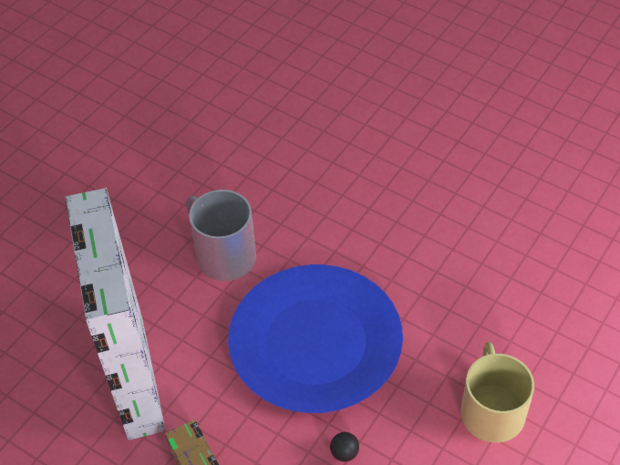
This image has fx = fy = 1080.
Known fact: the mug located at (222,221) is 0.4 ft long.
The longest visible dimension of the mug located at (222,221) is 0.4 ft.
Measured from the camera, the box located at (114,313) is 3.7 ft away.
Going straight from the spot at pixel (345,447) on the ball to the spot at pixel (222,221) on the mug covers 1.3 ft.
